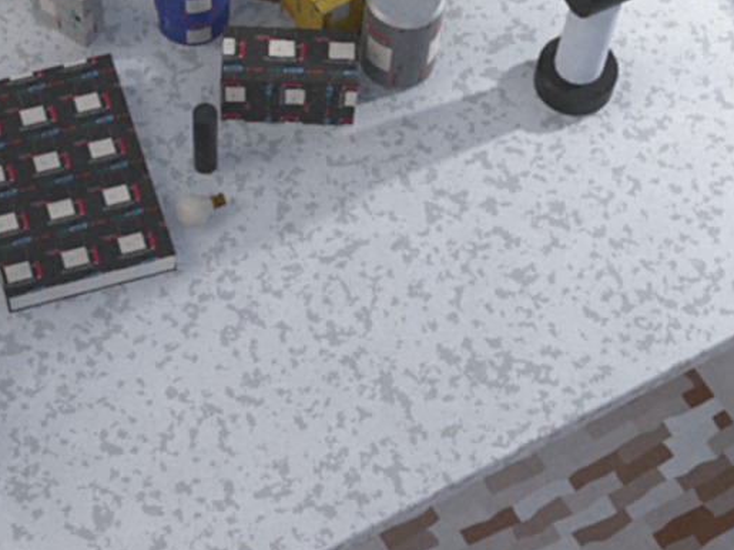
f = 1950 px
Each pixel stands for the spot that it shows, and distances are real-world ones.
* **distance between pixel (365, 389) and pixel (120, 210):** 0.9 ft
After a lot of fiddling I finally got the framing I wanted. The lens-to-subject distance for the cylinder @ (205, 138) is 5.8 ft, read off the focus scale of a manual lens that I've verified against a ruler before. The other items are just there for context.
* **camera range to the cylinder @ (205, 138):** 5.8 ft
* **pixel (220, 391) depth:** 5.6 ft
